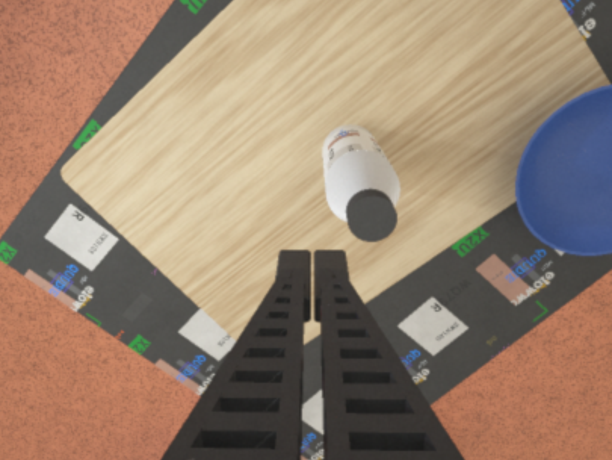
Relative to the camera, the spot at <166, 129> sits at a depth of 0.385 m.
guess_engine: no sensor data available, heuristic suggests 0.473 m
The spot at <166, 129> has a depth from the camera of 0.385 m.
